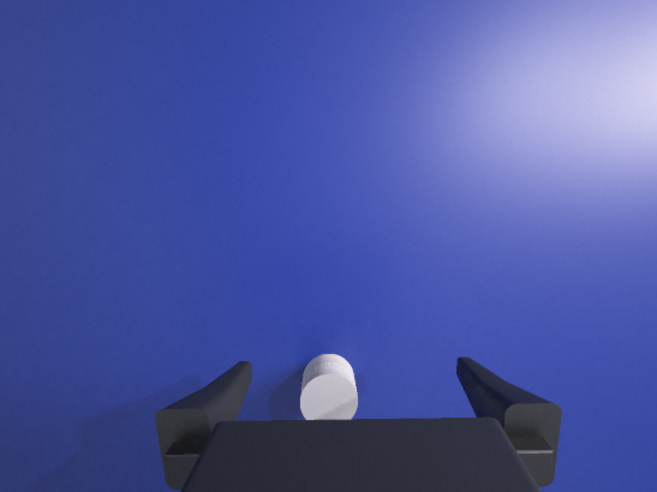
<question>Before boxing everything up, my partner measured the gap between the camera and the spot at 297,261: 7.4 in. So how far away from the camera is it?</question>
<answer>It's 7.4 in.</answer>
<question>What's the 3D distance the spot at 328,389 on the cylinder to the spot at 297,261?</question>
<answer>Straight line: 2.9 in.</answer>
